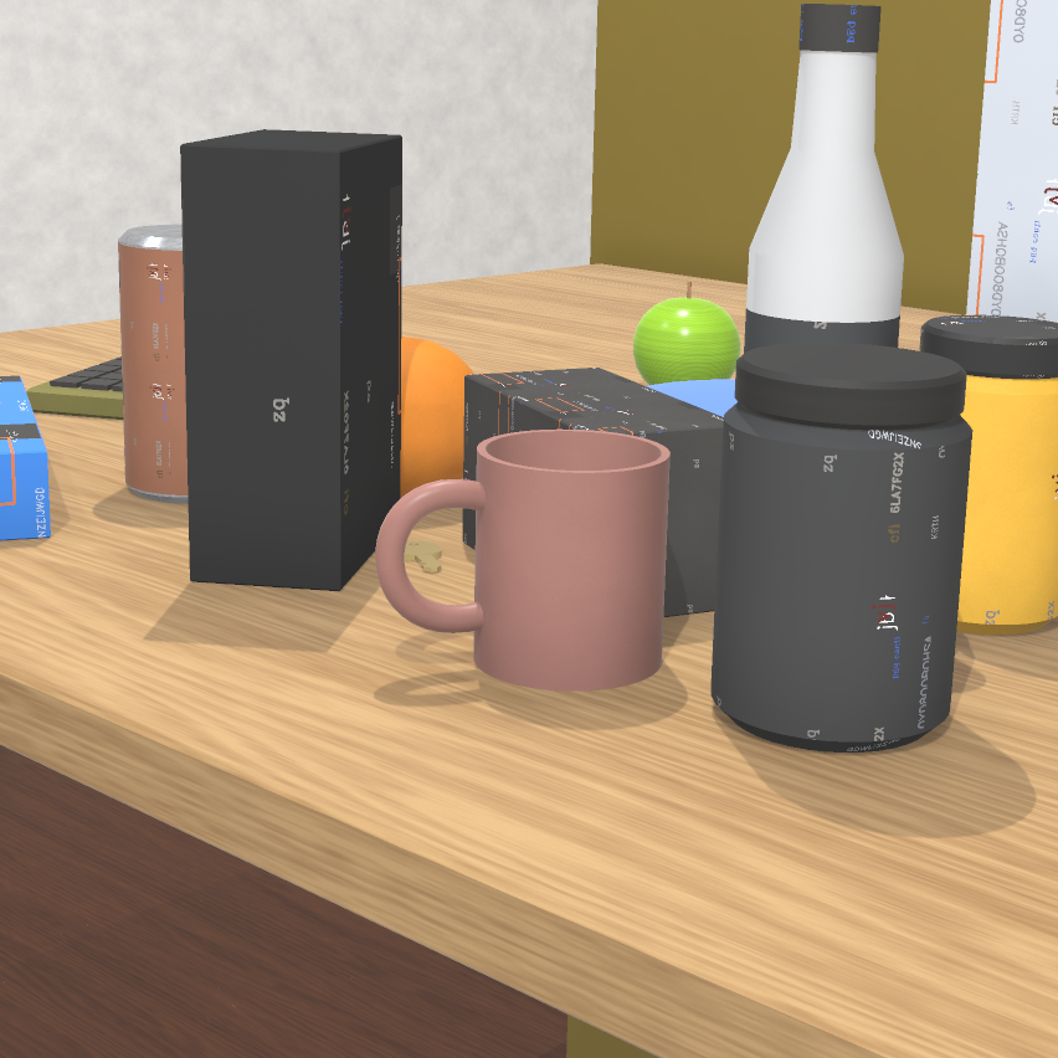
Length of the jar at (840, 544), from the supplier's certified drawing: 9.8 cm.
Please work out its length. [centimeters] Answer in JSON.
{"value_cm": 9.8}
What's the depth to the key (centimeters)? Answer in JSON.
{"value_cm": 57.7}
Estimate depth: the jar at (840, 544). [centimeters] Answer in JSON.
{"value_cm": 42}
